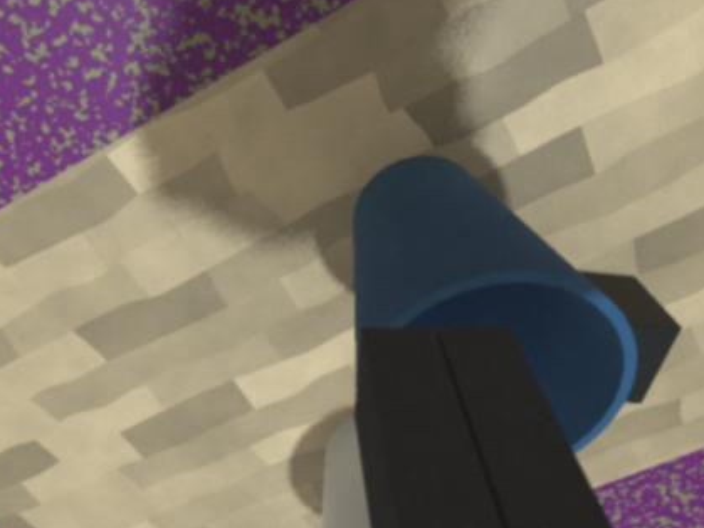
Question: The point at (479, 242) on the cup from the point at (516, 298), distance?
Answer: 2.4 inches

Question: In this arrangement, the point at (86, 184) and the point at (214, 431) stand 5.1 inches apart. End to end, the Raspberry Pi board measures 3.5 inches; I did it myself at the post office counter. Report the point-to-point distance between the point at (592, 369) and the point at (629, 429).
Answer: 6.3 inches

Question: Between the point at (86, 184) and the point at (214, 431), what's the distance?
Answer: 5.1 inches

